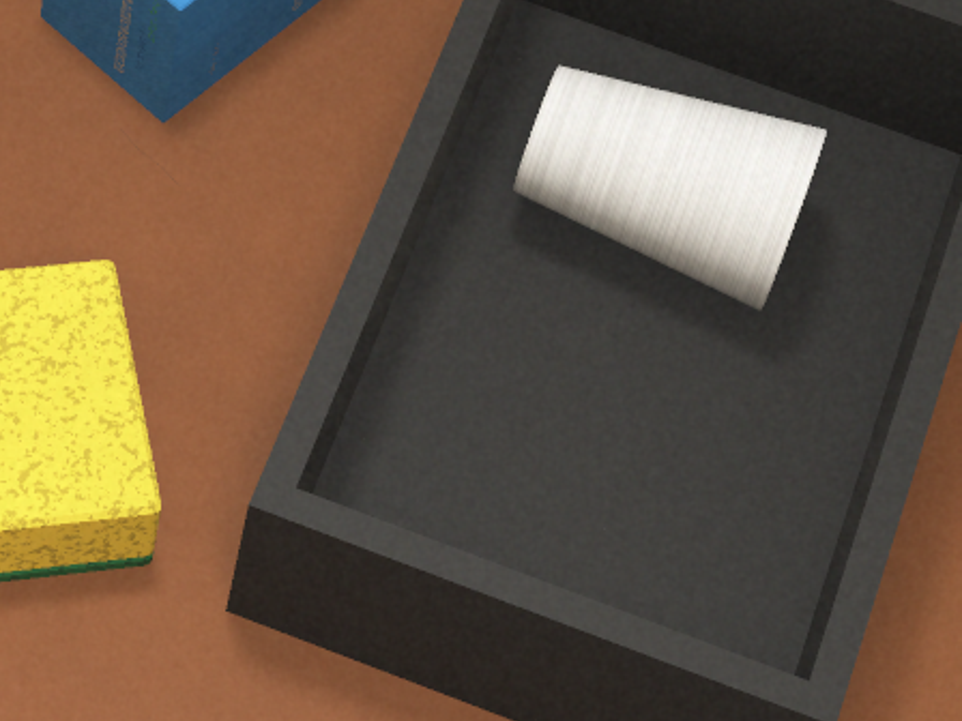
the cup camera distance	1.37 m
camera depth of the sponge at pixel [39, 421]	1.32 m
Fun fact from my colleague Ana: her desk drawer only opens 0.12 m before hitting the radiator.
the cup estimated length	0.1 m
